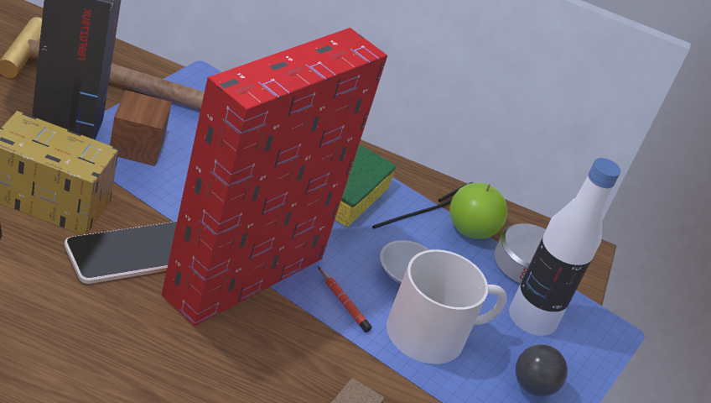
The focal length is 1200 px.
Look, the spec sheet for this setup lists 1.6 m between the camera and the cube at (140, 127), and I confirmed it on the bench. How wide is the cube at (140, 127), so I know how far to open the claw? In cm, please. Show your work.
Depth = 160.0 cm (from the question)
Opposite edges: (113, 121), (164, 134)
Apparent size = √((164 - 113)² + (134 - 121)²) = 53 px
Actual size = depth · apparent size / focal length = 160.0 · 53 / 1200 = 7.1 cm
